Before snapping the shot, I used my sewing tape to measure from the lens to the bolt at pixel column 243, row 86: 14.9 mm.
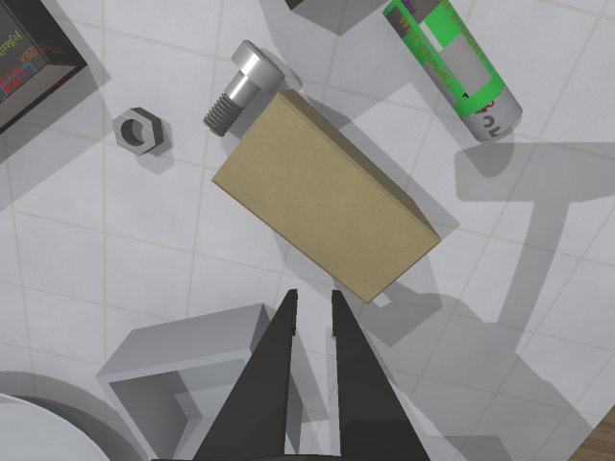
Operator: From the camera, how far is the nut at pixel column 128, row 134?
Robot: Looks like 17.2 cm.
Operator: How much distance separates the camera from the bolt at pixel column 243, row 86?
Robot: It looks closer to 14.9 cm, so I'd double-check that 14.9 mm.
